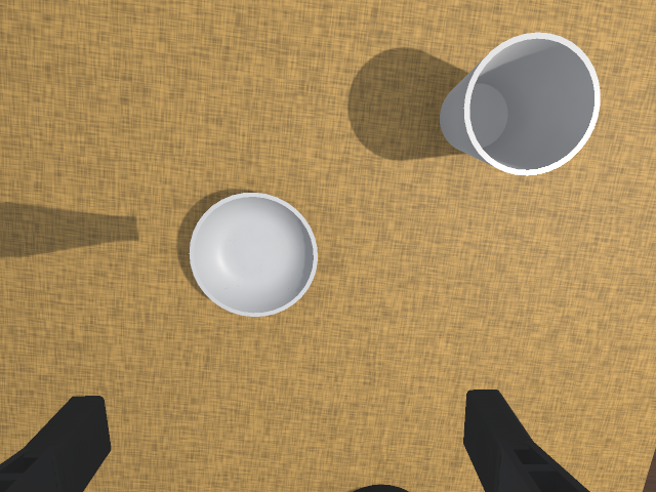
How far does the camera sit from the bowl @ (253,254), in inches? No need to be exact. Its depth is about 14 inches.
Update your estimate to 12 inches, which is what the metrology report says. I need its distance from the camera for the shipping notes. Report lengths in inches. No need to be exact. No need to estimate: it's 12 inches.
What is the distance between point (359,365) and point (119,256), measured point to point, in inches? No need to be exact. 7 inches
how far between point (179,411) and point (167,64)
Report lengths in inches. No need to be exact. I get 9 inches.
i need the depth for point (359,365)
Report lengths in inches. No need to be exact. 13 inches from the camera.
